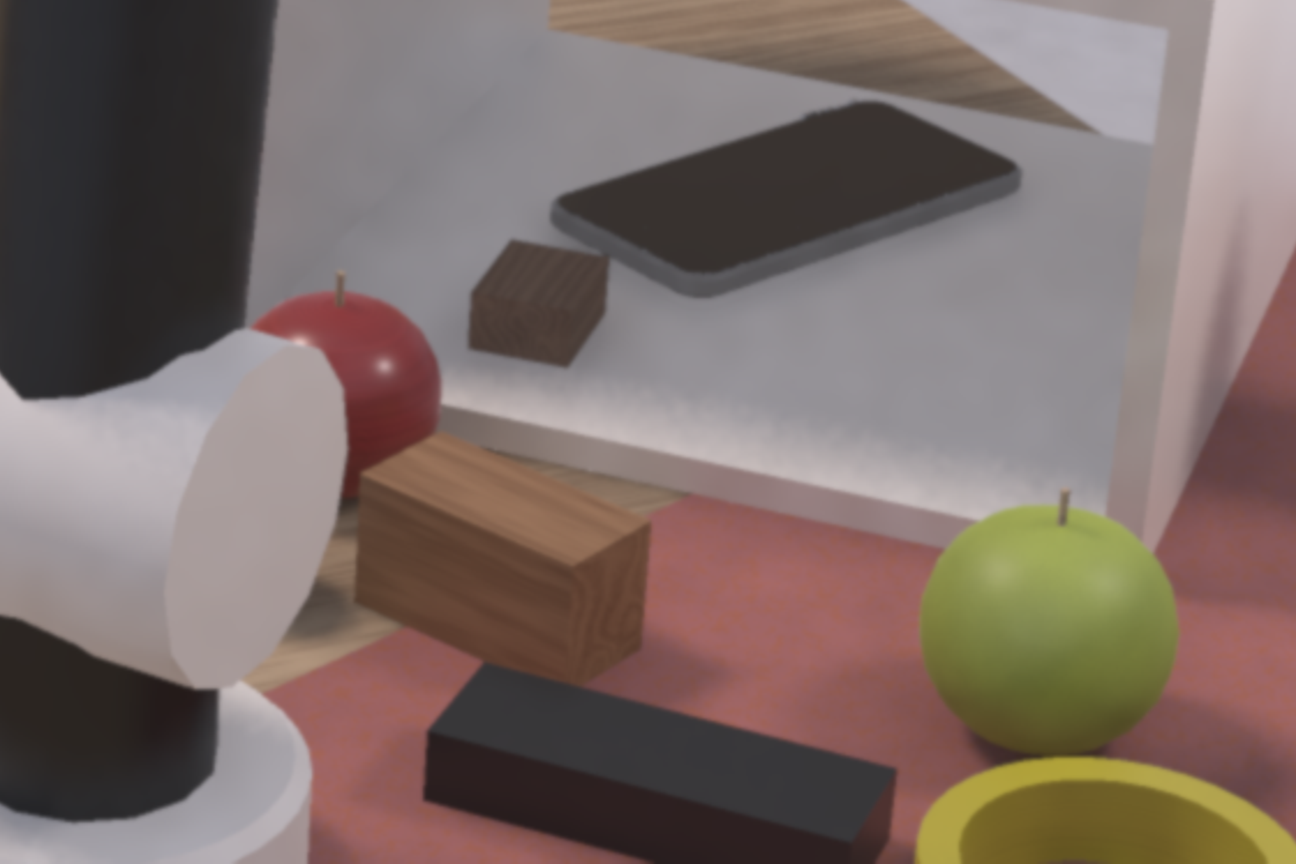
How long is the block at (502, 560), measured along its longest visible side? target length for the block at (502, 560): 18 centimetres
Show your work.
Depth ≈ 115.0 cm
Edges: (359, 502), (642, 622)
Size in the image = √((642 - 359)² + (622 - 502)²) = 307 px
Focal length ≈ 4270 px
True size = depth × size in the image / focal length = 115.0 × 307 / 4270 = 8.3 cm
